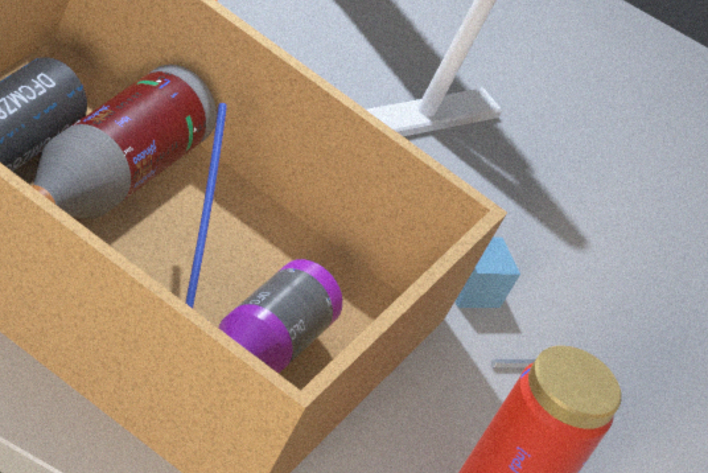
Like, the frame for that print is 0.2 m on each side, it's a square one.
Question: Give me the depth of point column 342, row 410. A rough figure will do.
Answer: 1.6 m

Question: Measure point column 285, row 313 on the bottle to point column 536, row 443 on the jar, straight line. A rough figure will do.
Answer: 0.2 m

